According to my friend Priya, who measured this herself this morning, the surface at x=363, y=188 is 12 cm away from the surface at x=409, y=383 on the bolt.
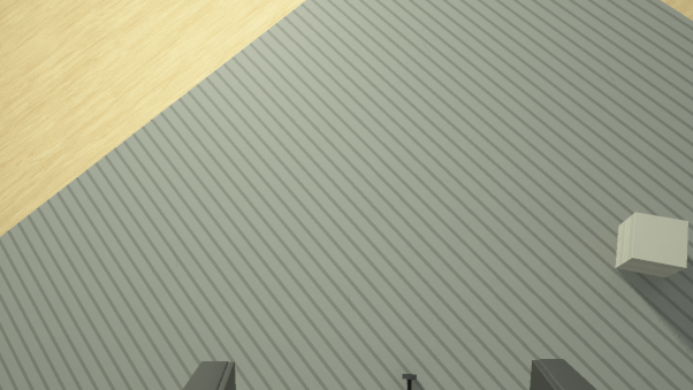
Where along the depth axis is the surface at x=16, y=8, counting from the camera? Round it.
It's 131 cm away.

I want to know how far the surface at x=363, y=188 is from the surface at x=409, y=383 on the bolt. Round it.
No need to estimate: it's 12 cm.

